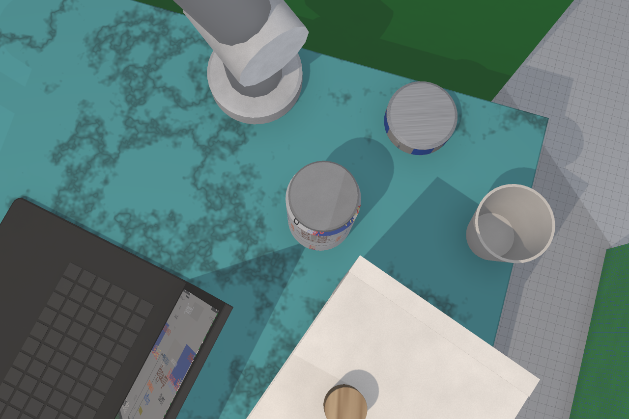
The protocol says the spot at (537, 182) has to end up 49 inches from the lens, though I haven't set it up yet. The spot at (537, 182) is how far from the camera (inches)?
59.9
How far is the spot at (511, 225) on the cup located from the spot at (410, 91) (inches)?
8
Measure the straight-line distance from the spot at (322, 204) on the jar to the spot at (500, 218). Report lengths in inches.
10.4
